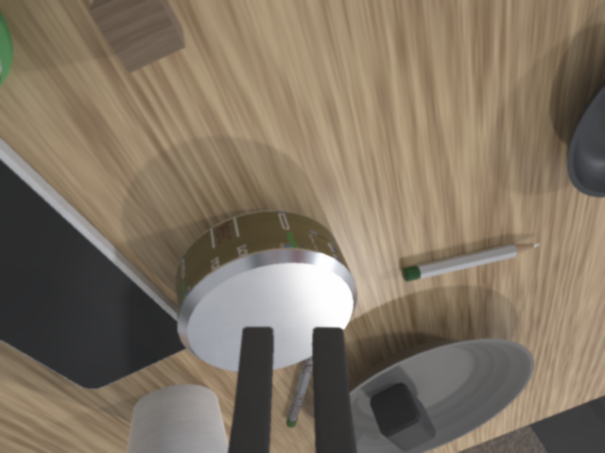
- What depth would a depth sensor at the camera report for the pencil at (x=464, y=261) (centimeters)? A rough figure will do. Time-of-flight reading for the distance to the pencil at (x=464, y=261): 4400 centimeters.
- It looks closer to 26 centimeters, so I'd double-check that 4400 centimeters.
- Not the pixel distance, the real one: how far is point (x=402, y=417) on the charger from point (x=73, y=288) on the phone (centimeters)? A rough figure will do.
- around 24 centimeters
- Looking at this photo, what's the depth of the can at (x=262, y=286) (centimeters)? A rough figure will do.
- around 19 centimeters
